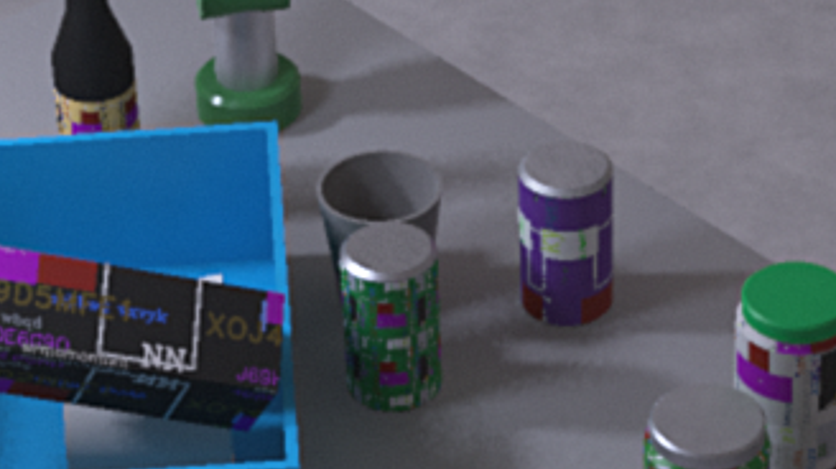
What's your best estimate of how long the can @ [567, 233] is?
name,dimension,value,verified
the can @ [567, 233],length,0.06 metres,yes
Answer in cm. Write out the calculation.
True size ≈ 6.0 cm, as given
There's nothing to calculate: the length is 6.0 cm.
